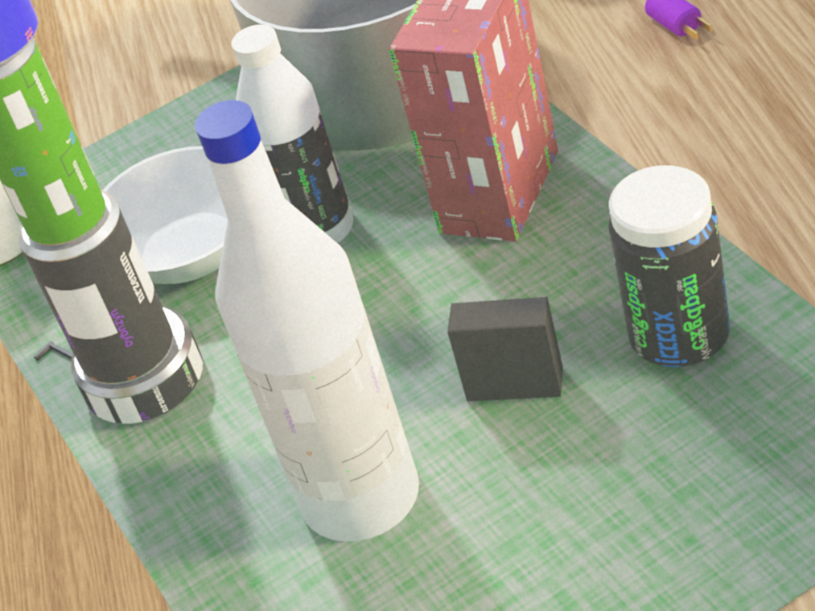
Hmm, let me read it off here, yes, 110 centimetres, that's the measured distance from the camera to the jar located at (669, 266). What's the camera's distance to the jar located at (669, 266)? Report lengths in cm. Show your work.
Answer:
Depth = 110.0 cm (as stated)
No estimate is needed, so the answer is 110.0 cm.
